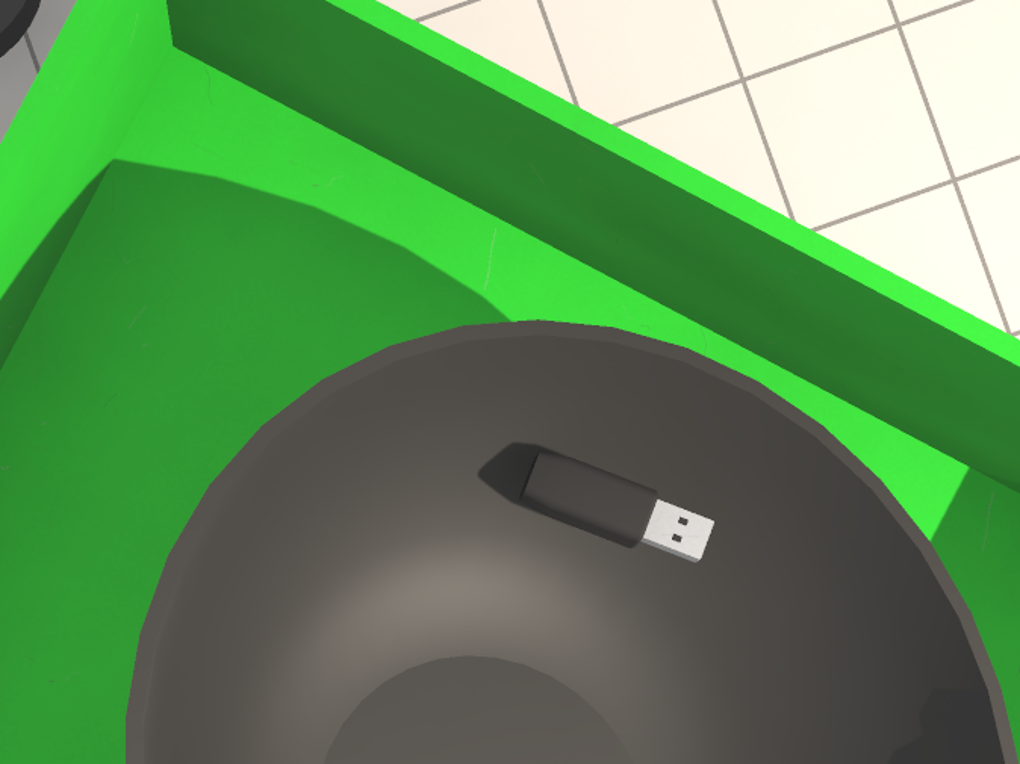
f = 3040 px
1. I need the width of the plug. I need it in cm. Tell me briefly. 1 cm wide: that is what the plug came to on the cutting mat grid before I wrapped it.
It's 1 cm, as stated.
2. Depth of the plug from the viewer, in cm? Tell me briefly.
49 cm from the camera.
